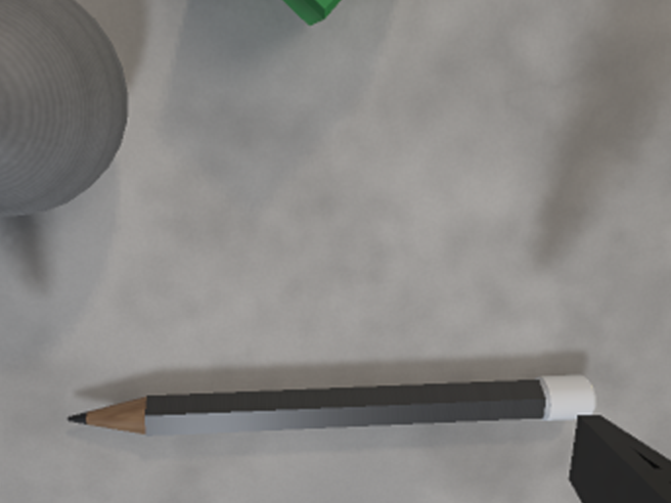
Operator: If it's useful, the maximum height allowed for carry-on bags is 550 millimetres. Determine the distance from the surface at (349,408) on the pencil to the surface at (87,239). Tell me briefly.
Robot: Close to 66 millimetres.
